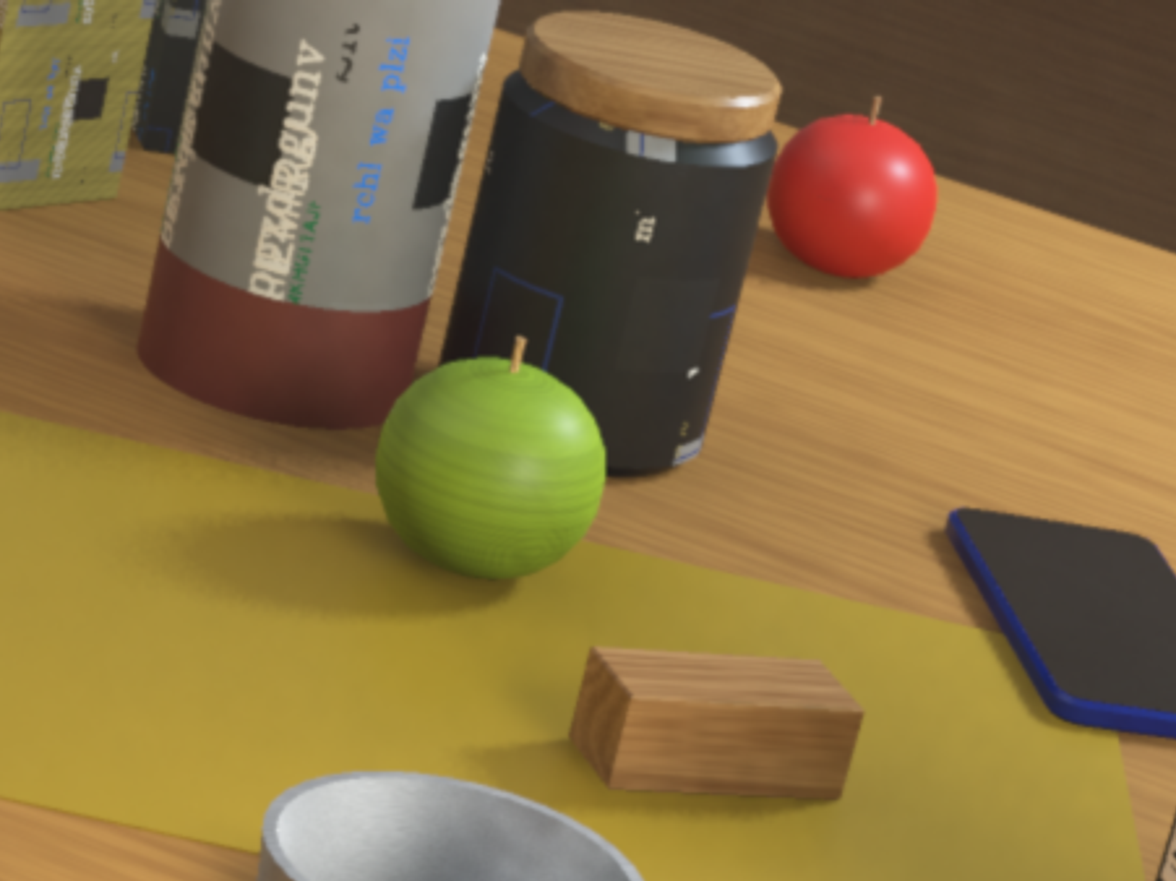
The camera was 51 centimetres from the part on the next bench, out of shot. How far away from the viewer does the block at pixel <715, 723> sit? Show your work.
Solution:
Physical size ~ 7.7 cm
Opposite edges: (575, 716), (856, 733)
Size in the image = sqrt((856 - 575)**2 + (733 - 716)**2) = 282 px
Focal length ~ 4870 px
Distance from the camera = focal length * physical size / size in the image = 4870 * 7.7 / 282 = 133.0 cm
